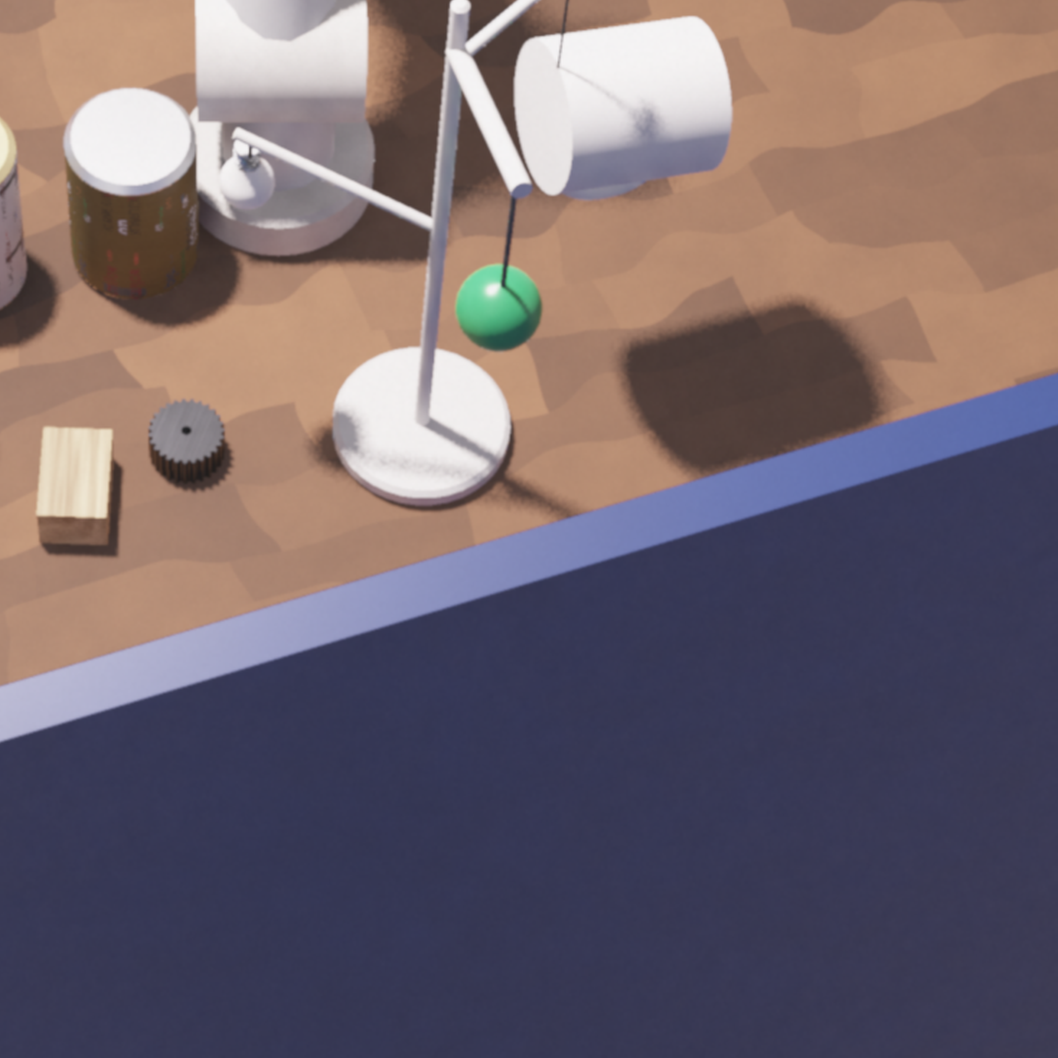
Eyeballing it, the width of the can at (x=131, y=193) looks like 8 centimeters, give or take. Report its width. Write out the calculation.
Distance from the camera ≈ 189.2 cm
Endpoints: (68, 194), (197, 192)
Size in the image = √((197 - 68)² + (194 - 192)²) = 129 px
Focal length ≈ 3390 px
Physical size = distance from the camera × size in the image / focal length = 189.2 × 129 / 3390 = 7.2 cm
